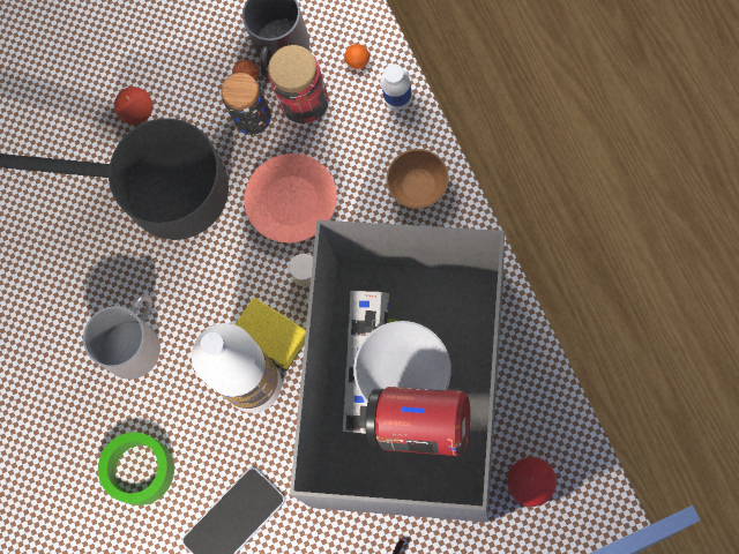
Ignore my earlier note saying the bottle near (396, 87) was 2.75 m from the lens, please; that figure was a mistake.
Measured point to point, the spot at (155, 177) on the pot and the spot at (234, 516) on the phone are 0.55 m apart.
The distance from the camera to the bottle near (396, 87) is 2.1 m.
